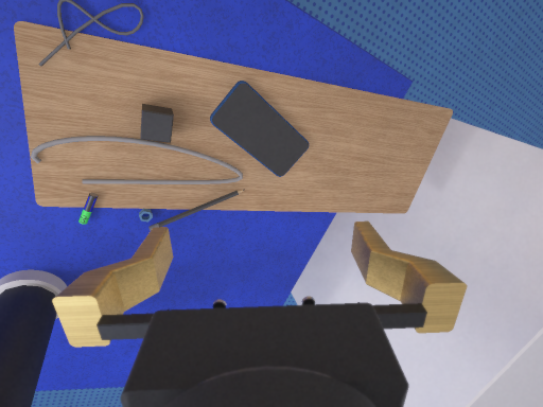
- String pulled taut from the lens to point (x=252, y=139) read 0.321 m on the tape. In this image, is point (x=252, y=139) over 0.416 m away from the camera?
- no
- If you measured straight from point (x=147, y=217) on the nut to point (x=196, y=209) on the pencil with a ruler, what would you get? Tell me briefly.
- Straight line: 0.05 m.
